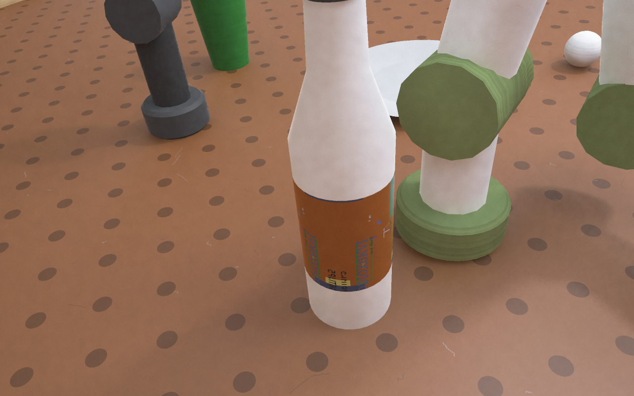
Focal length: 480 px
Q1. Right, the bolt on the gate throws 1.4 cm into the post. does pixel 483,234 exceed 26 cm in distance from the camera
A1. yes

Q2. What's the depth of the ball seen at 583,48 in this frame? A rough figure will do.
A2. about 58 cm

